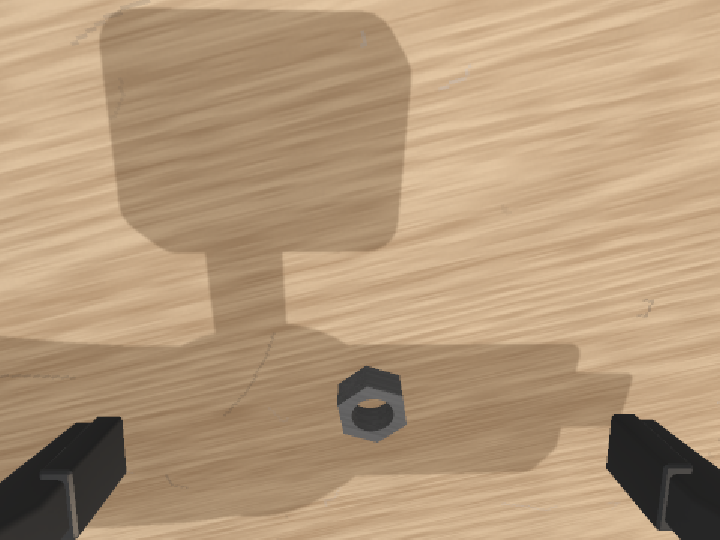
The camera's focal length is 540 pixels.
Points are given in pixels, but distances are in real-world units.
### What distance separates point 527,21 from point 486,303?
0.062 m.

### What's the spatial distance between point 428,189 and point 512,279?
0.031 m.

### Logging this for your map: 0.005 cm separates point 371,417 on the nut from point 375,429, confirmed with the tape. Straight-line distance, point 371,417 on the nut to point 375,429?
That 0.005 cm doesn't fit this picture. I'd estimate 0.005 m.

